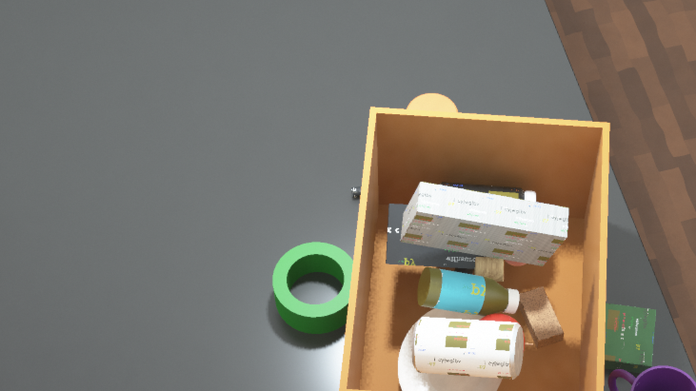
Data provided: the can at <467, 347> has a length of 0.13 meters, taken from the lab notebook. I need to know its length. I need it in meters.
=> 0.13 meters
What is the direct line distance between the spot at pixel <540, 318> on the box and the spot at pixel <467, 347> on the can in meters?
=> 0.26 meters
